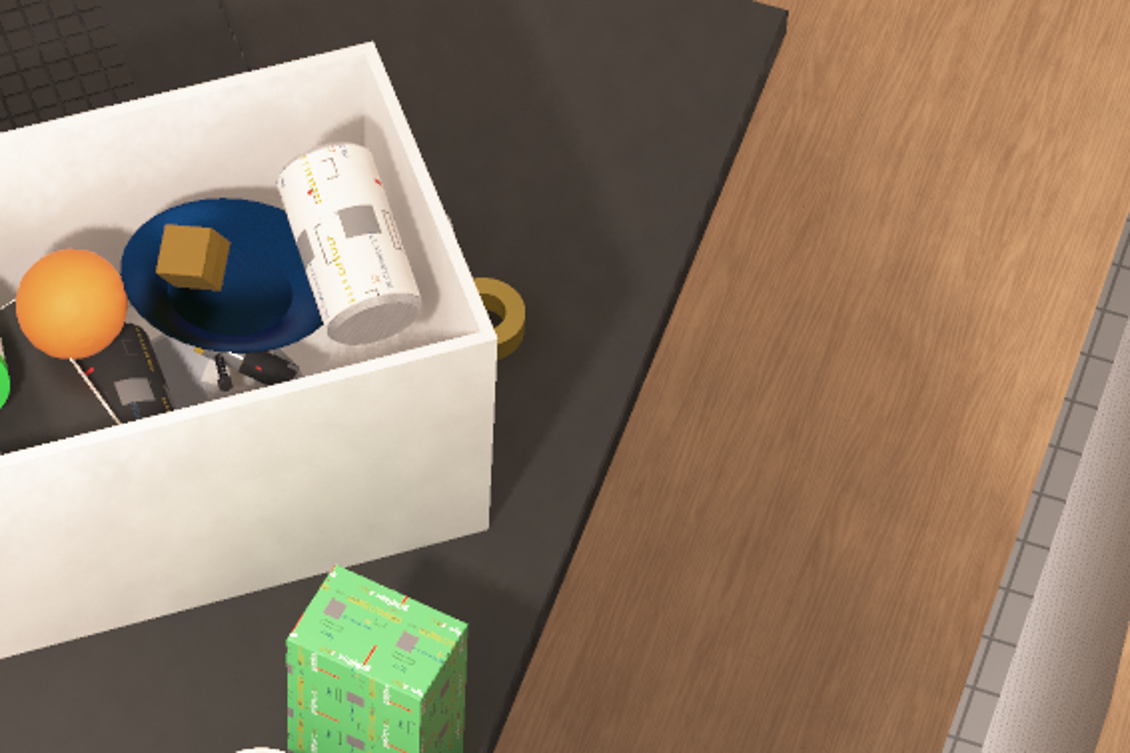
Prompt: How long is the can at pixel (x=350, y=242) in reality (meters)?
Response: 0.13

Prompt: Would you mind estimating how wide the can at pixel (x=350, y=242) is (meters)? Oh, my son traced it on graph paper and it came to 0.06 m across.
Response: 0.06

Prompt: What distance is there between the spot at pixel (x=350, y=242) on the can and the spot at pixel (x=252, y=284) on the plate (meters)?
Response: 0.1

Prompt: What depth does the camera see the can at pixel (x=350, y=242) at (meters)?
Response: 3.08

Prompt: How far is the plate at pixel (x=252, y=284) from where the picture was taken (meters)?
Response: 3.15

